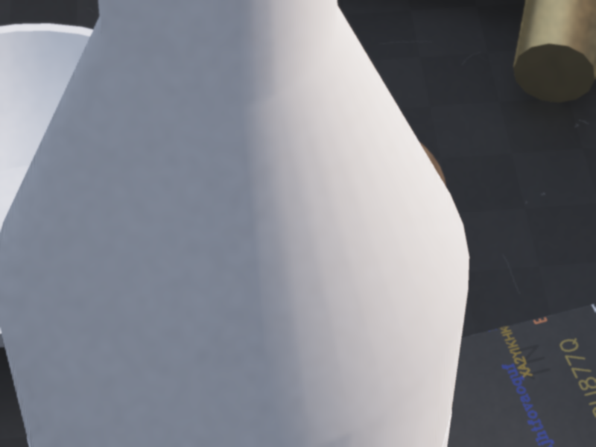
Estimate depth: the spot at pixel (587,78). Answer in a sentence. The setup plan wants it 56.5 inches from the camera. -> The camera is separated from the spot at pixel (587,78) by 20.5 inches.
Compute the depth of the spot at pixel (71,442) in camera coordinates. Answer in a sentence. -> The z-distance from the camera to the spot at pixel (71,442) is 9.5 inches.
